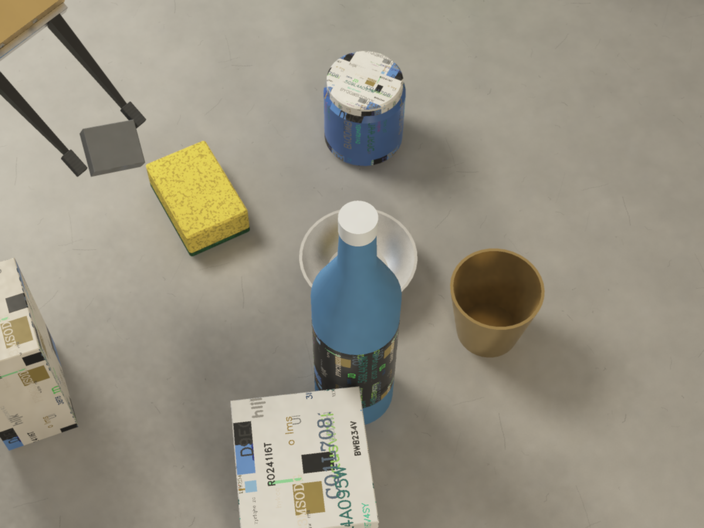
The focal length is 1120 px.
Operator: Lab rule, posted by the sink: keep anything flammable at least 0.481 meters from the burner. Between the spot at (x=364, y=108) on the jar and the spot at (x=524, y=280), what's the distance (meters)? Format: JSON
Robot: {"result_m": 0.243}
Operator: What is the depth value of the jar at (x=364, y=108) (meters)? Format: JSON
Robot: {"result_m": 1.148}
